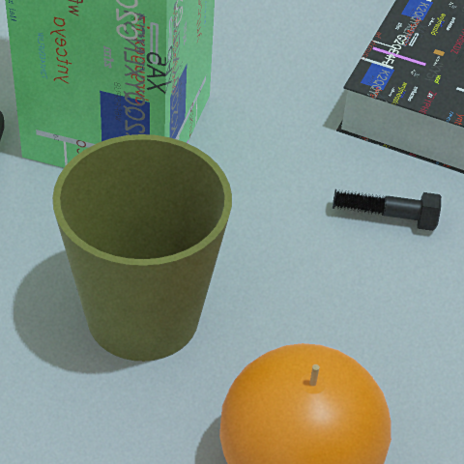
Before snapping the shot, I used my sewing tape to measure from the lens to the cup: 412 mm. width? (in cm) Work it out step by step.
Depth ≈ 41.2 cm (from the question)
Opposite edges: (57, 222), (214, 267)
Size in the image = √((214 - 57)² + (267 - 222)²) = 163 px
Focal length ≈ 1230 px
Real size = depth × size in the image / focal length = 41.2 × 163 / 1230 = 5.5 cm
